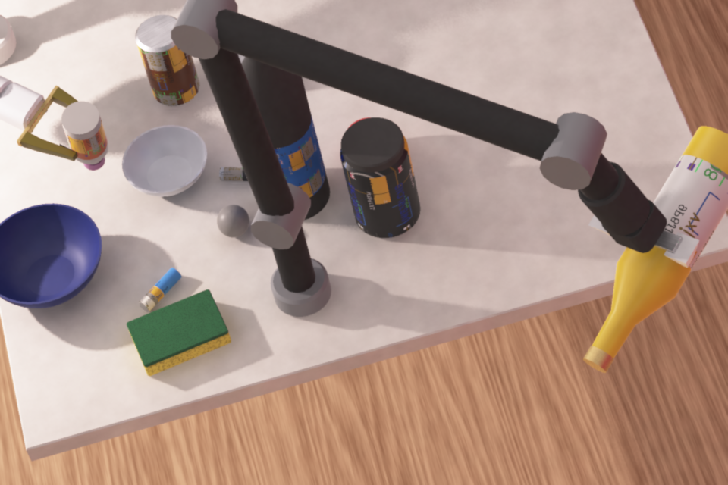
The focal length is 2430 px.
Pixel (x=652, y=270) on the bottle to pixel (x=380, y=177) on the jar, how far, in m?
0.45 m
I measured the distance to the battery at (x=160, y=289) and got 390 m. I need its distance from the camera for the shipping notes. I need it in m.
About 3.13 m, going by the photo. Is 390 m a typo?
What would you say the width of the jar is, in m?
0.09 m
